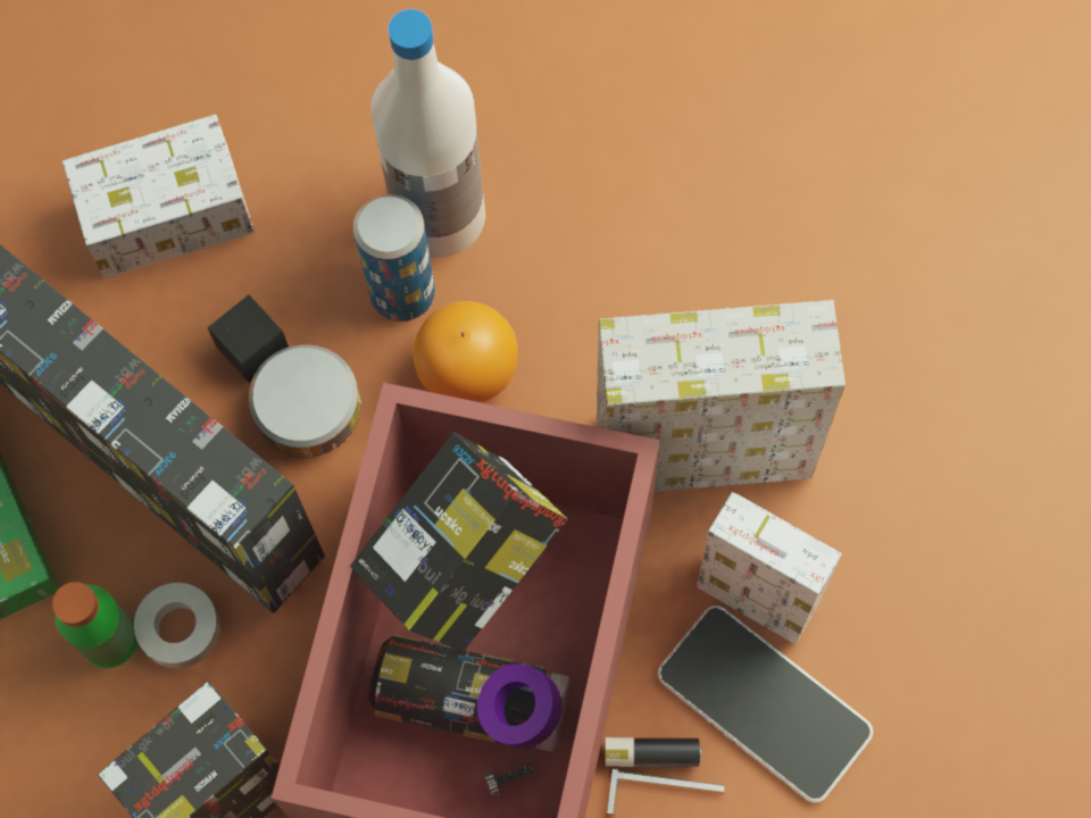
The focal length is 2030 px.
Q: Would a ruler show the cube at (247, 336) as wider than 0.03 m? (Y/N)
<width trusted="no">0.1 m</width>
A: Y.
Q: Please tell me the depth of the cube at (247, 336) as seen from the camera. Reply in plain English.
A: It's roughly 1.59 m from the lens.
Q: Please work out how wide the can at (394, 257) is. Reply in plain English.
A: About 0.05 m.
